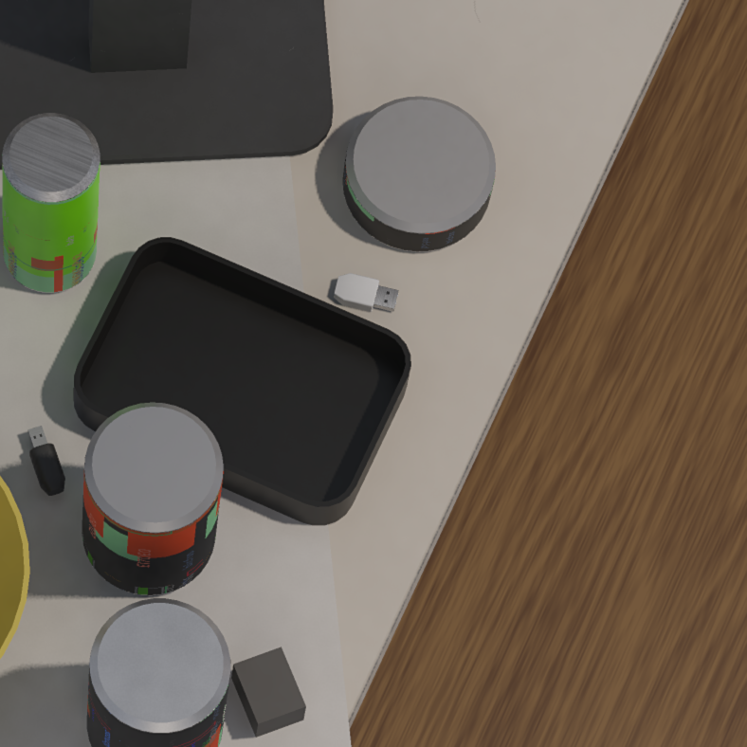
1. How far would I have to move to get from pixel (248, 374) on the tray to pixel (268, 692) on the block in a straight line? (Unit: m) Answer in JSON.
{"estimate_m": 0.19}
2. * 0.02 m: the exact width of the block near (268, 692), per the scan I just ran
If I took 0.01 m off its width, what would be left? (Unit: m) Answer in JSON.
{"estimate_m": 0.01}
